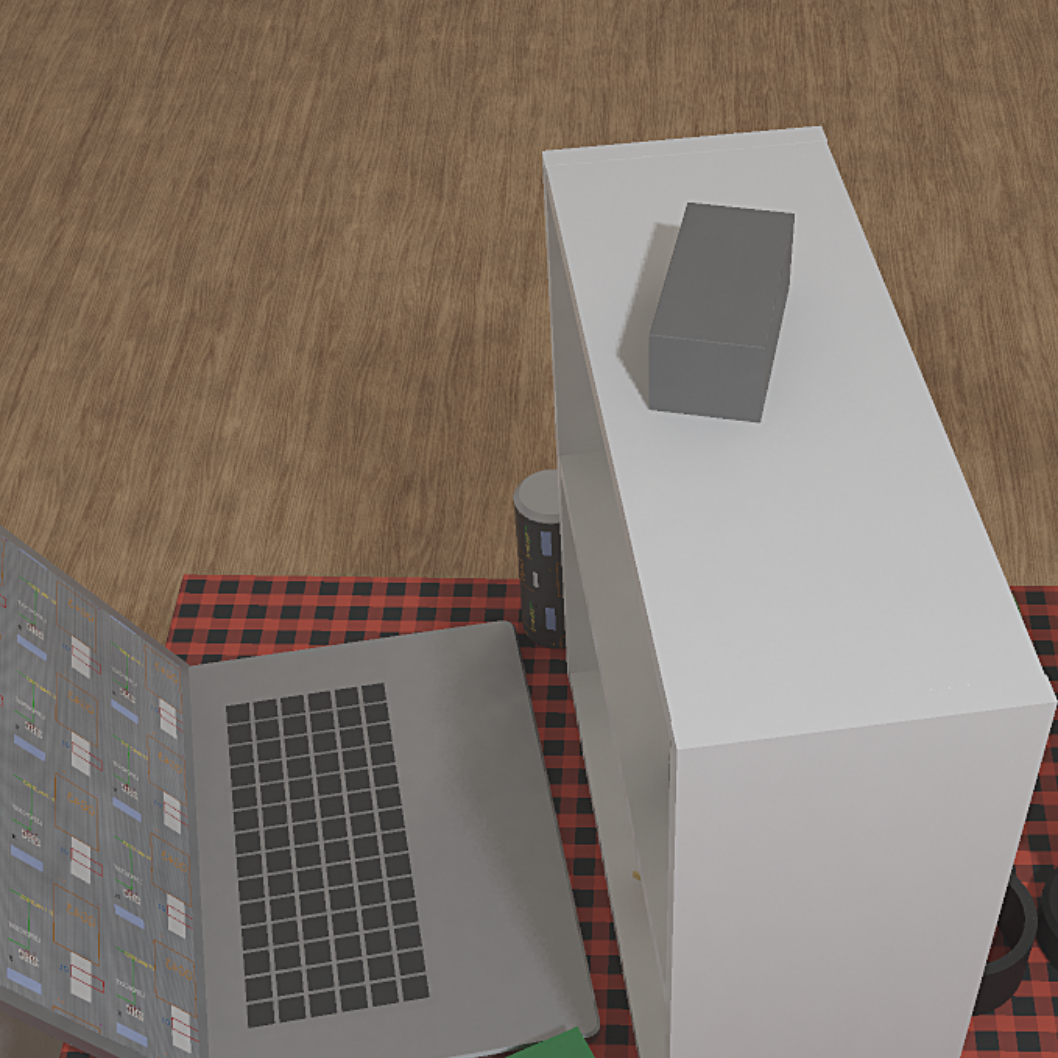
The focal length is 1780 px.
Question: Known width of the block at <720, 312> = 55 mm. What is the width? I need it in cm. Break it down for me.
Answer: Physical size = 5.5 cm (given)
So the width is 5.5 cm.
